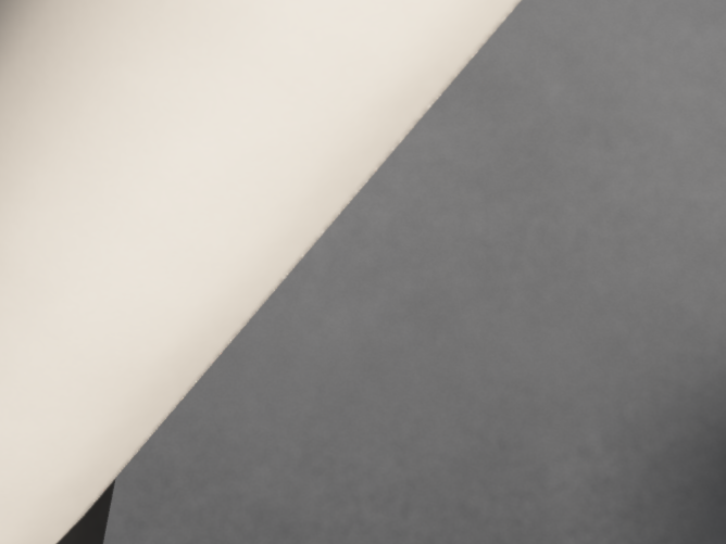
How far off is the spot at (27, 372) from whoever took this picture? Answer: 33.1 centimeters
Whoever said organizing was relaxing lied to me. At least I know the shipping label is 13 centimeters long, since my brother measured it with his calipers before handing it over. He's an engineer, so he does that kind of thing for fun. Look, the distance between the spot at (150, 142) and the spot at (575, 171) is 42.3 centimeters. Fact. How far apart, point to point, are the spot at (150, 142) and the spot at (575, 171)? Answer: 42.3 centimeters
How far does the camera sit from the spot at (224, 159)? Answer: 28.5 centimeters
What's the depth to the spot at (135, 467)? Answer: 64 centimeters
